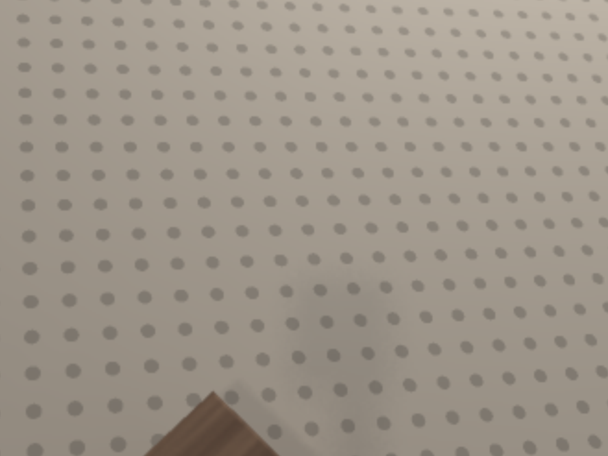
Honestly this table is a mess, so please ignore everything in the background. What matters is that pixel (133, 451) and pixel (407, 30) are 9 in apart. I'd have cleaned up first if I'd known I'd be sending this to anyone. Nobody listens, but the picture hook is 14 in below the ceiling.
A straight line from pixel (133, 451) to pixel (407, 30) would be 9 in long.
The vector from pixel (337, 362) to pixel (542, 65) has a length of 7 in.
